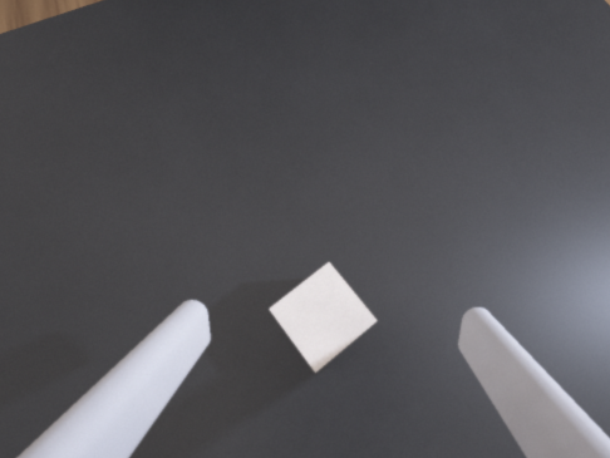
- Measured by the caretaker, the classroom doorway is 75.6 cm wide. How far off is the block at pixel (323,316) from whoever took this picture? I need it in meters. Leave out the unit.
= 0.118
